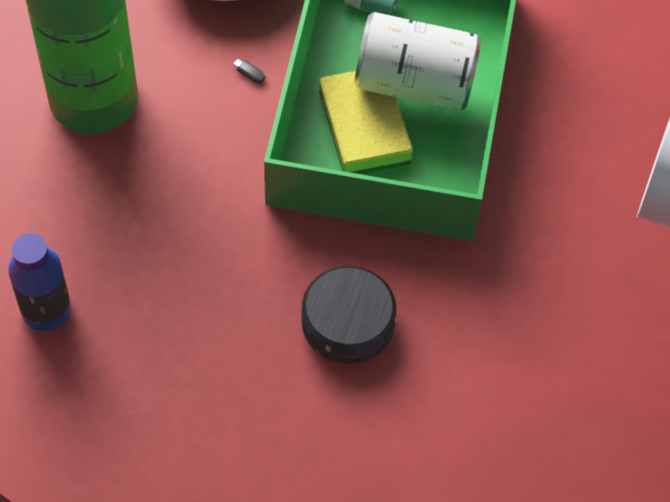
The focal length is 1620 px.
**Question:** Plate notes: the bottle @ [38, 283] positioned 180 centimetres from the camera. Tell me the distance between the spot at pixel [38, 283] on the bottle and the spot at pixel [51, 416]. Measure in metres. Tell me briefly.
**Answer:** 0.16 m

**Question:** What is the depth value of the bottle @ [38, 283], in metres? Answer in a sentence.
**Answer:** The camera is 1.8 m from the bottle @ [38, 283].

